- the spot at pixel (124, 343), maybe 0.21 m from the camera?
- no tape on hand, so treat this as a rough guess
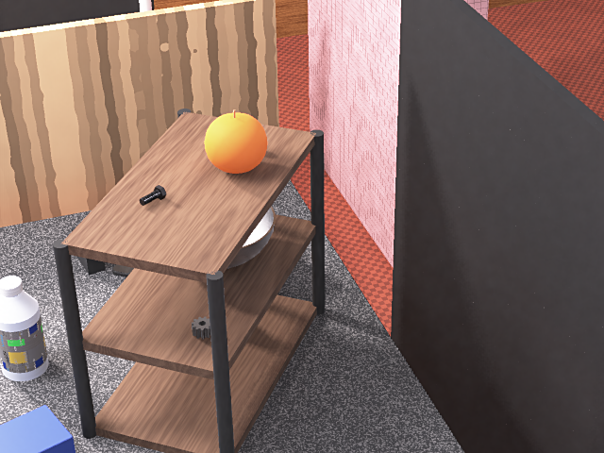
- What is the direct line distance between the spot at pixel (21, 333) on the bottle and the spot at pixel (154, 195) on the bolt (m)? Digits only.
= 0.3
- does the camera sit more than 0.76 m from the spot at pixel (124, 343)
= yes
